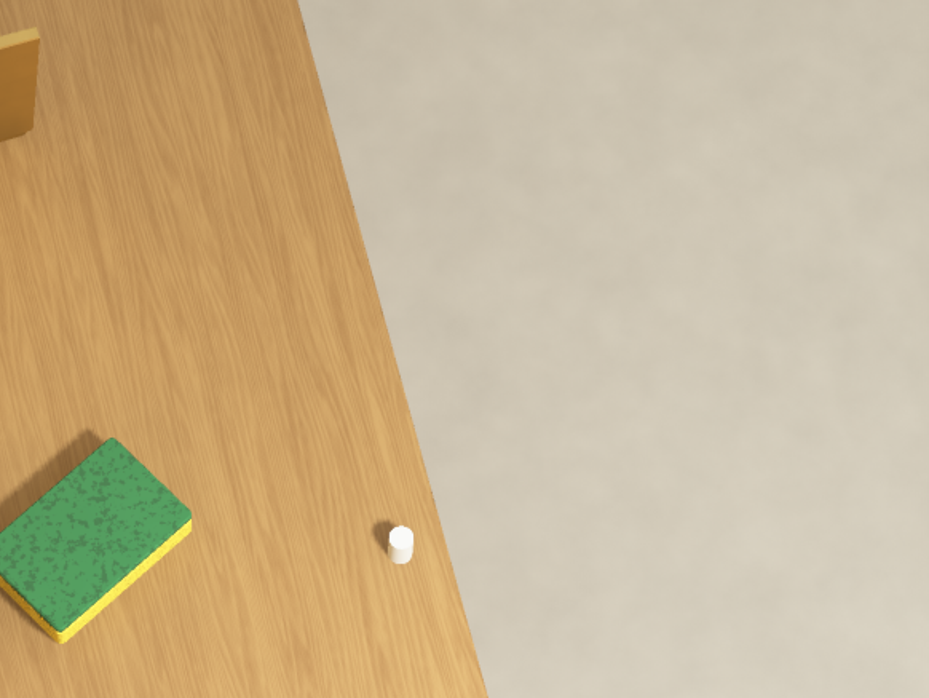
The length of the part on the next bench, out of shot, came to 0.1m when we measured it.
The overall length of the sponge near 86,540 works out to 0.12m.
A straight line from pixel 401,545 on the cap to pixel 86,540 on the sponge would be 0.2m long.
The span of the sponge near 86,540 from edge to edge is 0.08m.
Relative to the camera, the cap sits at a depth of 2.79m.
